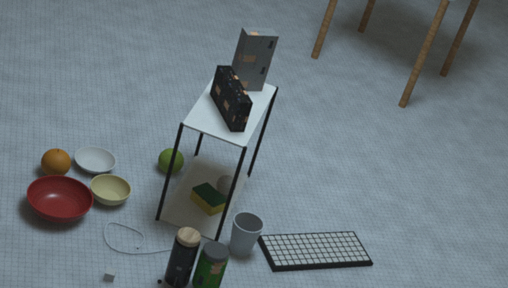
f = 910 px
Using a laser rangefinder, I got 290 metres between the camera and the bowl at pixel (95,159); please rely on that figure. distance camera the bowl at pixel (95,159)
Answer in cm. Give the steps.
290 metres can't be right, so I'll go by the picture.
True size ≈ 11.4 cm
Opposite edges: (74, 157), (115, 162)
Size in the image = √((115 - 74)² + (162 - 157)²) = 41 px
Depth = focal length · true size / size in the image = 910 · 11.4 / 41 = 253.0 cm
